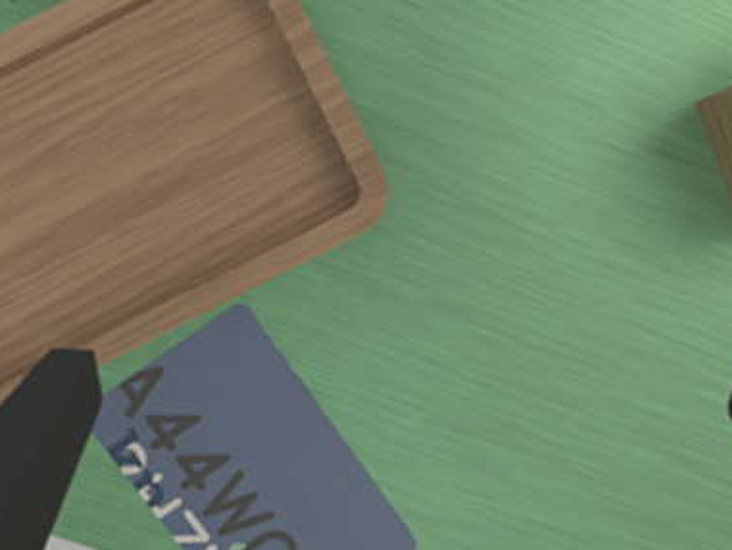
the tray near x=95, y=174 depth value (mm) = 207
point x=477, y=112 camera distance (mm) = 212
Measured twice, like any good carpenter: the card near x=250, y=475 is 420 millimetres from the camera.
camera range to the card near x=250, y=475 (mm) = 420
